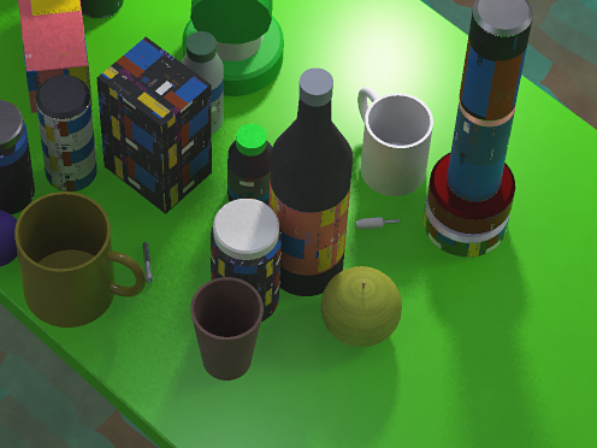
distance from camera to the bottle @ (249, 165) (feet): 6.6
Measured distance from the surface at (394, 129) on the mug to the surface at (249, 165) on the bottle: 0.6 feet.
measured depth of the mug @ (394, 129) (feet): 7
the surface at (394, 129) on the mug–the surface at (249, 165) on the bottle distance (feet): 0.6
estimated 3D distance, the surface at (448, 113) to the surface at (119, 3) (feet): 1.3
